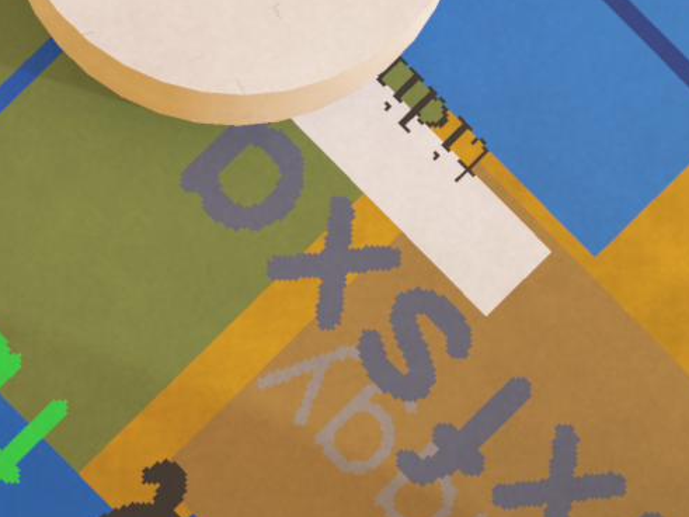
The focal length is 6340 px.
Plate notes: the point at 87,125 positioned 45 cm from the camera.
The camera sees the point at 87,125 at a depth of 45 cm.
